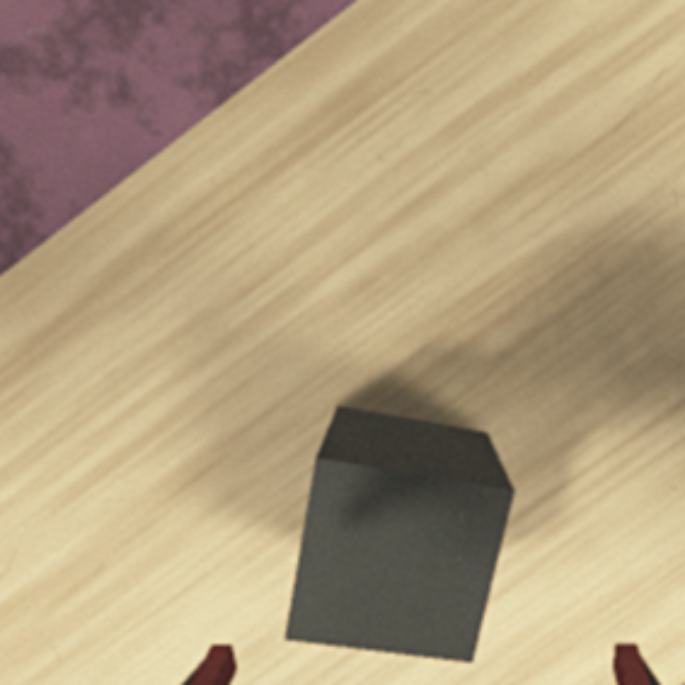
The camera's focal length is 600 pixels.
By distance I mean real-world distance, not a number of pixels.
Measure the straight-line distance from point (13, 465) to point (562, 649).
23.6 cm
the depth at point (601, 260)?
22.1 cm
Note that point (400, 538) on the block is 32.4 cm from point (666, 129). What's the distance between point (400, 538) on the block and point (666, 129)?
32.4 cm
